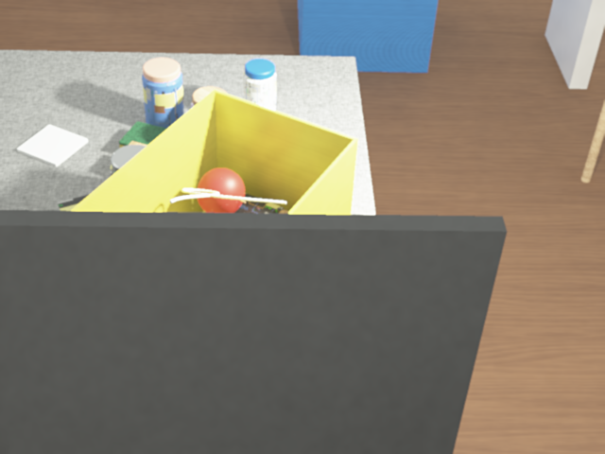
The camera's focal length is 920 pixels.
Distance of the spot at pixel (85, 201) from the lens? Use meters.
1.26
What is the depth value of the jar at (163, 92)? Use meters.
1.7
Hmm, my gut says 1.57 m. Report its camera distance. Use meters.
1.7
